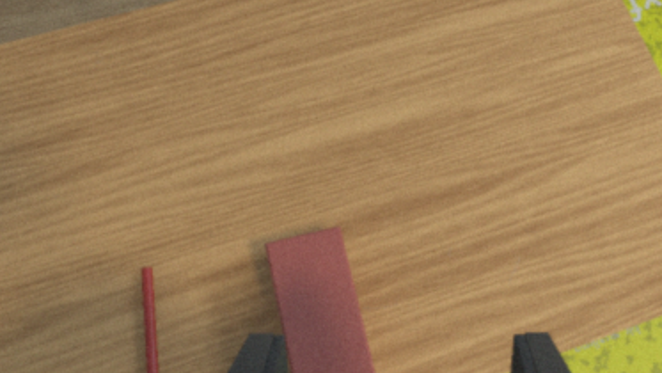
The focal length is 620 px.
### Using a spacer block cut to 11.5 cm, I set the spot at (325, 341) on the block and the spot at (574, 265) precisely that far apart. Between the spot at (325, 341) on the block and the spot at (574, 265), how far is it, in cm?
11.5cm

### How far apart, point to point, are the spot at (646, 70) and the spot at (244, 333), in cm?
22.7cm

